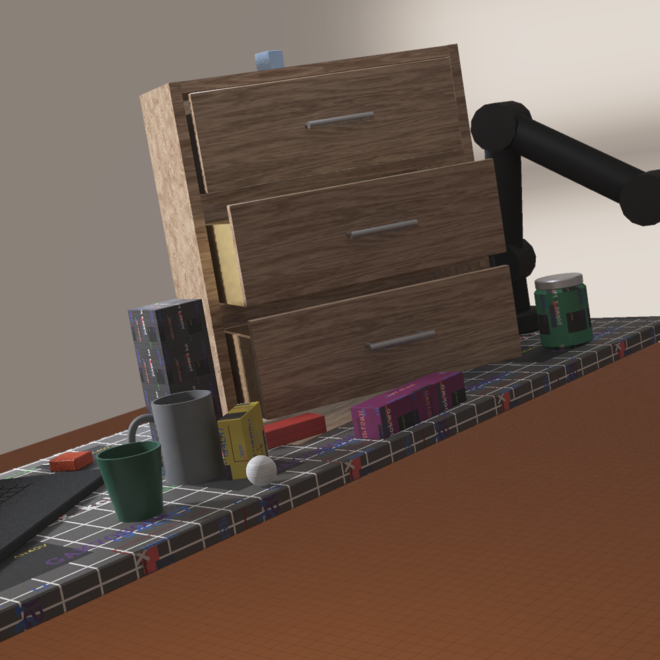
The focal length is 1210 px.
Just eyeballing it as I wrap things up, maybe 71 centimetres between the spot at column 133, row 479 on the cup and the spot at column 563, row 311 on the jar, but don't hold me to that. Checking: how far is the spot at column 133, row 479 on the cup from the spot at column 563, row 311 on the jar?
approx 83 centimetres

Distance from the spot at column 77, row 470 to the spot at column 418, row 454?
roughly 345 centimetres

